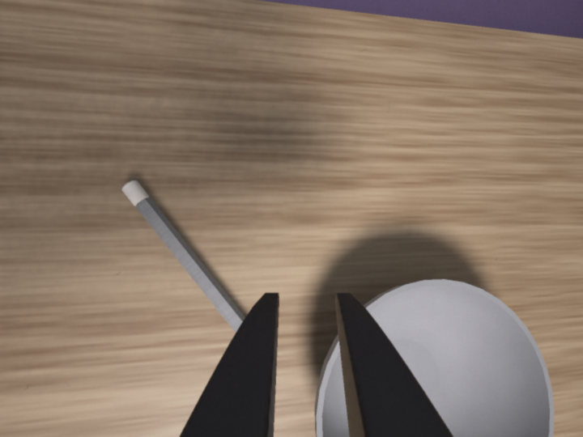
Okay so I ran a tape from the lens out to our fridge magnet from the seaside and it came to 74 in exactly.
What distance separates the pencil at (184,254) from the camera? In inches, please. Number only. 8
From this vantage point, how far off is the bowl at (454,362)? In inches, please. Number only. 9
